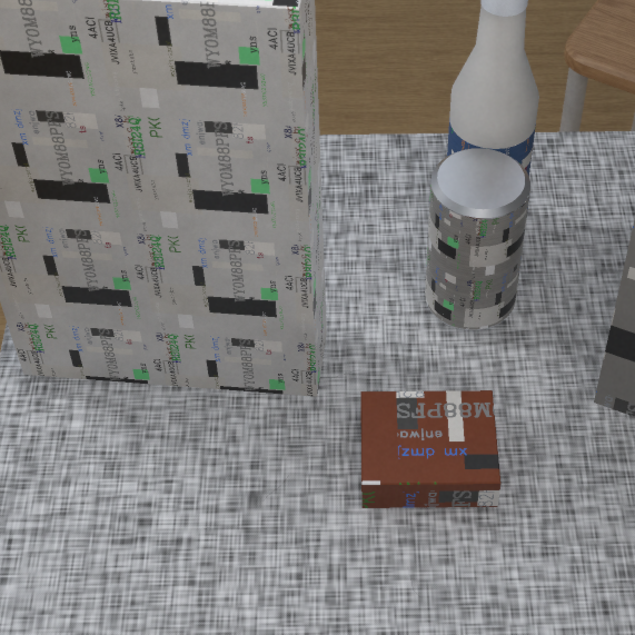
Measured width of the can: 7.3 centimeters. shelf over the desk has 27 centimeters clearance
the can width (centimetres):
7.3
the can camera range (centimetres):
98.3
